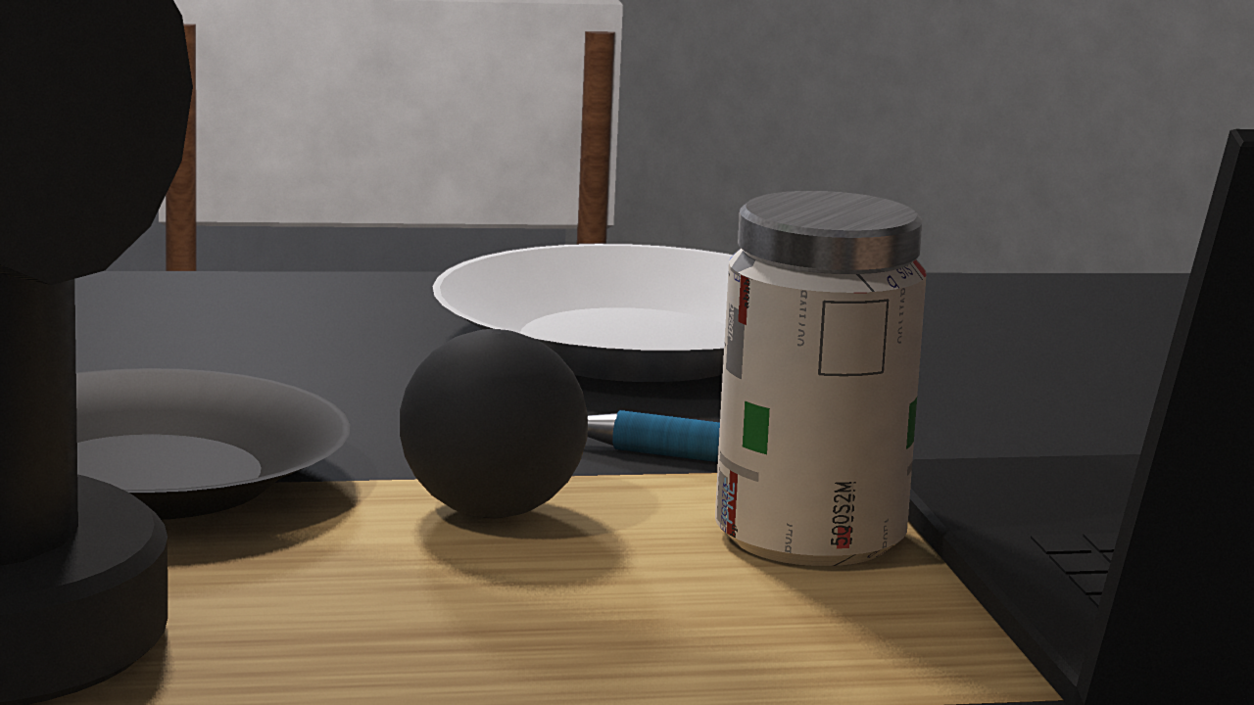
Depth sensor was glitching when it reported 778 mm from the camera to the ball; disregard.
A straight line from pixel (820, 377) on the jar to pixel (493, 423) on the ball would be 113 mm long.
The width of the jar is 66 mm.
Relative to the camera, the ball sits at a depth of 940 mm.
